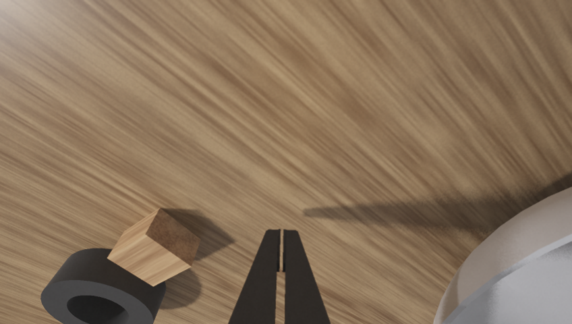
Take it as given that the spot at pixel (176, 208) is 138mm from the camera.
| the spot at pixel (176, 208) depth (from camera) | 138mm. |
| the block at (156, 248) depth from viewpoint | 130mm. |
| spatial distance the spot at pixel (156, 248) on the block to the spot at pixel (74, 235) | 55mm. |
